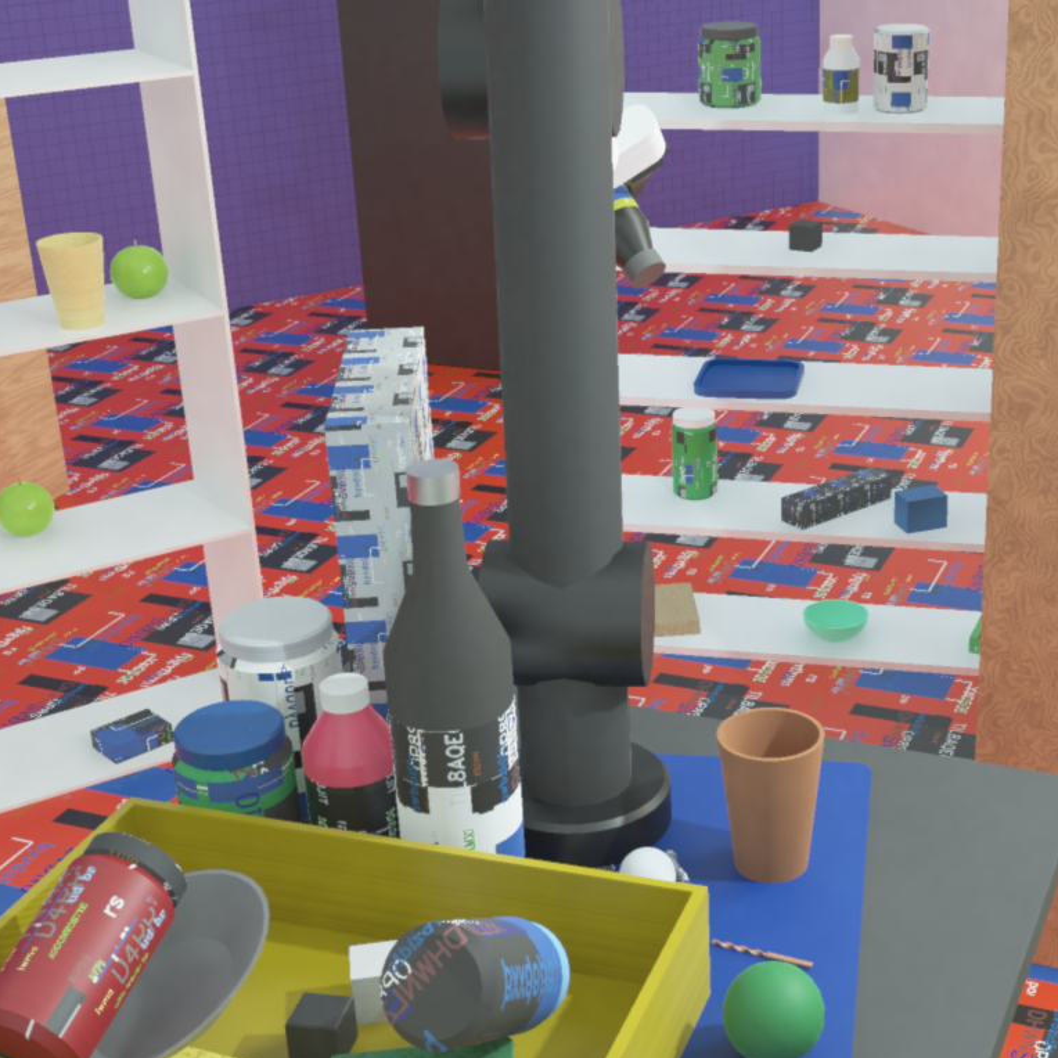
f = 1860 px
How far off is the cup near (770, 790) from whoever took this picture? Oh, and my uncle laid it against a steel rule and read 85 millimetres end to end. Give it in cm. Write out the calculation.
Actual span: about 8.5 cm (from the question)
Endpoints: (770, 708), (770, 882)
Span in the image = 882 - 708 = 174 px
Depth = focal length * actual span / span in the image = 1860 * 8.5 / 174 = 90.9 cm
